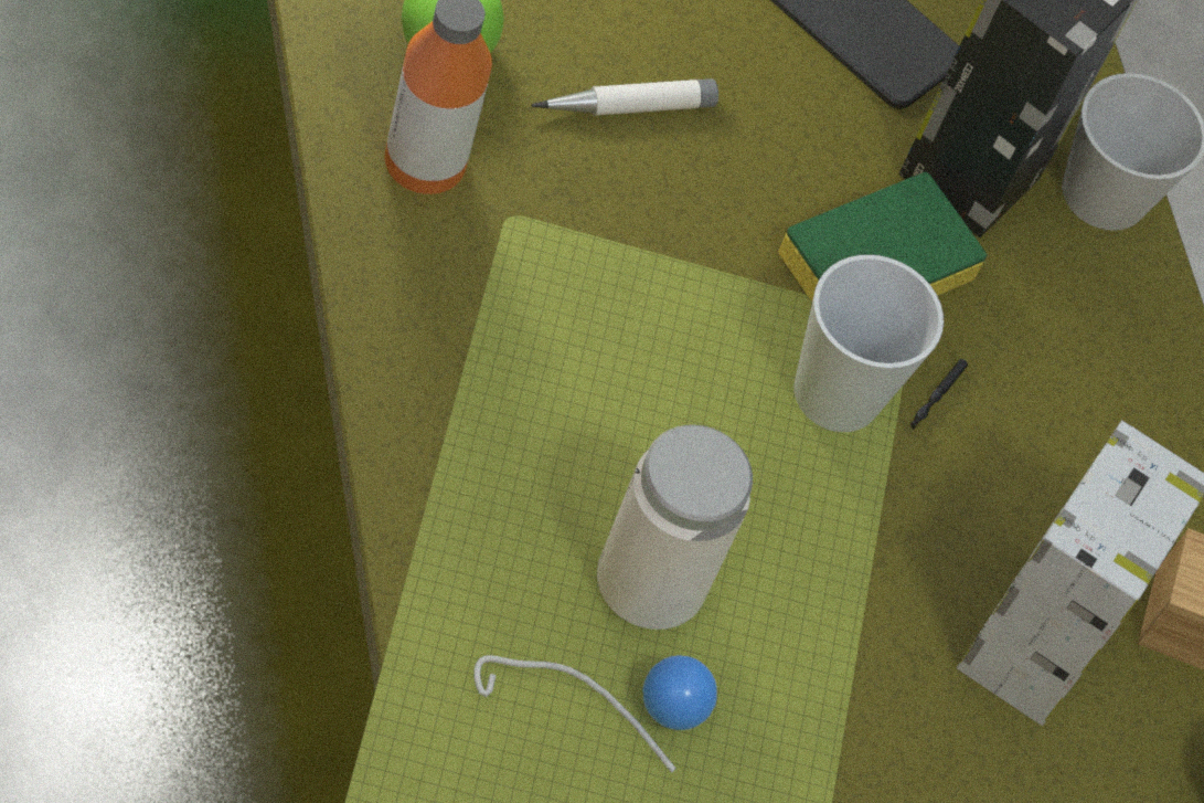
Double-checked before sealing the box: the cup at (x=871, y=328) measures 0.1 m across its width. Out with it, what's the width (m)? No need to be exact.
0.1 m

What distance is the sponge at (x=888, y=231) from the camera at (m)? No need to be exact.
about 1.6 m

